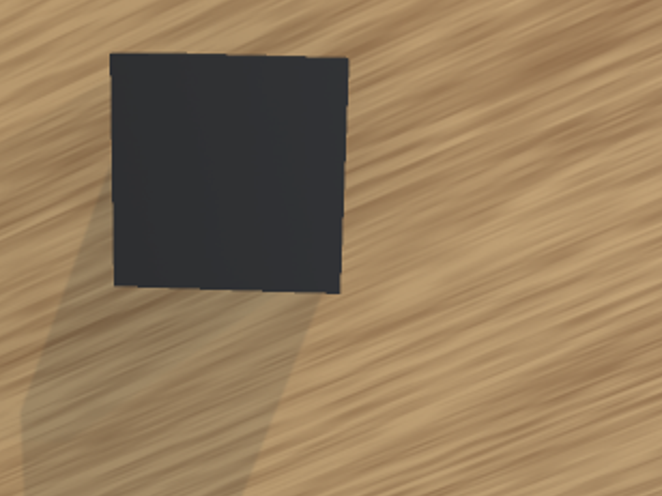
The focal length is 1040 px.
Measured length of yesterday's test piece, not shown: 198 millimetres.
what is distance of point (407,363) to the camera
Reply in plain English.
Maybe 262 millimetres.
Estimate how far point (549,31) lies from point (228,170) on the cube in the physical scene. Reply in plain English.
89 millimetres or so.
